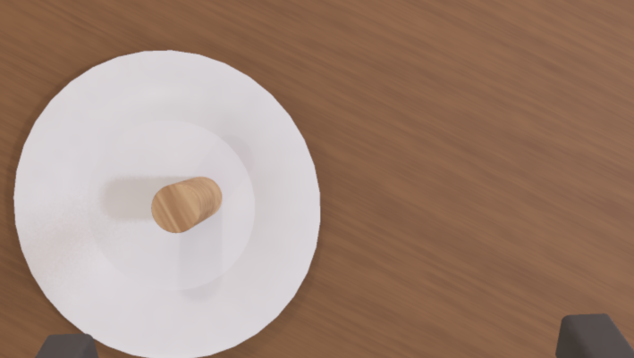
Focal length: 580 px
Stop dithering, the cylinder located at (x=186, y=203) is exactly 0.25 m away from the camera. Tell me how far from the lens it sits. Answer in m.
0.25
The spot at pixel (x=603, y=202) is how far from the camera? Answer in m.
0.29
